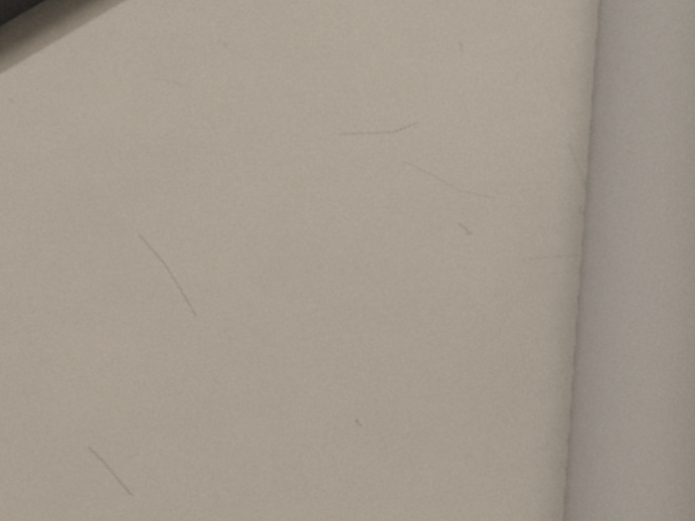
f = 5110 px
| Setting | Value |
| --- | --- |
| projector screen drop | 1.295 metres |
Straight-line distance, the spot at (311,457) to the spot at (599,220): 0.052 metres.
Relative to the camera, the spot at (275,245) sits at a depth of 0.746 metres.
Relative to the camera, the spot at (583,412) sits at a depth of 0.689 metres.
